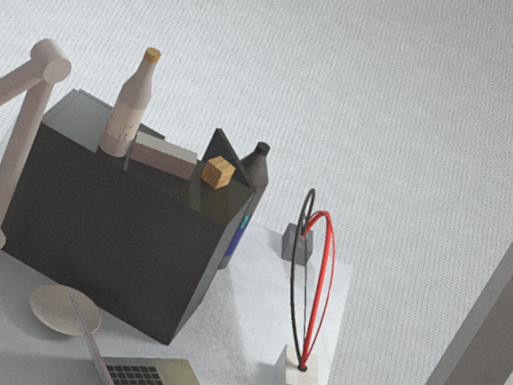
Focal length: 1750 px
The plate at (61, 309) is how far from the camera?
3.53 metres

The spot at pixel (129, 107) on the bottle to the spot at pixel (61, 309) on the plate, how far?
0.45 metres

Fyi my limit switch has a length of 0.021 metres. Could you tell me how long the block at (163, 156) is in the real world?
0.13 metres

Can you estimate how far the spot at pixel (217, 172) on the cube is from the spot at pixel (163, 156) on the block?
0.11 metres

